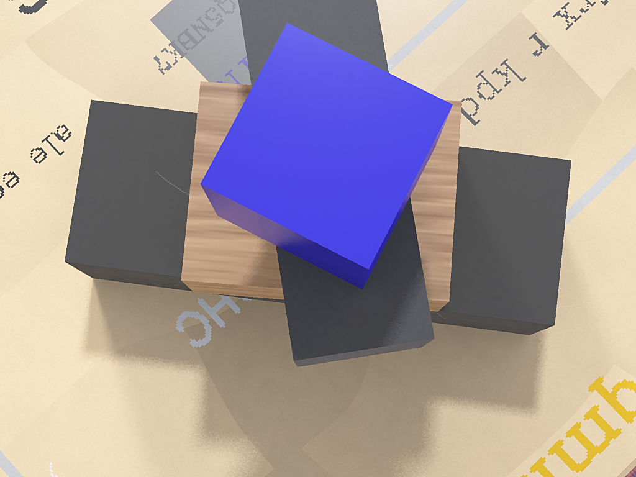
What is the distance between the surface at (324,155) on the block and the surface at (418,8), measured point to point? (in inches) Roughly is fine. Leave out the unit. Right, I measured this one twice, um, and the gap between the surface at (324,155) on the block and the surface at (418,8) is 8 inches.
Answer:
8
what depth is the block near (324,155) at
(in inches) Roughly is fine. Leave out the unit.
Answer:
11
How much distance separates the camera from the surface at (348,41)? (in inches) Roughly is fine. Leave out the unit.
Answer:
13
